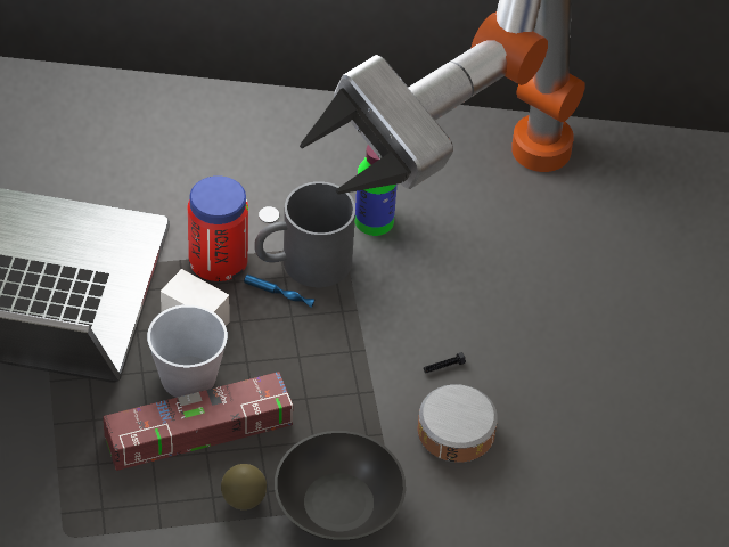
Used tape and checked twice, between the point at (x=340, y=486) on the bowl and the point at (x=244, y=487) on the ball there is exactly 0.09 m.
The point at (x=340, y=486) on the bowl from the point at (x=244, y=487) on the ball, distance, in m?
0.09 m
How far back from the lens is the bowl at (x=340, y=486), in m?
about 1.87 m
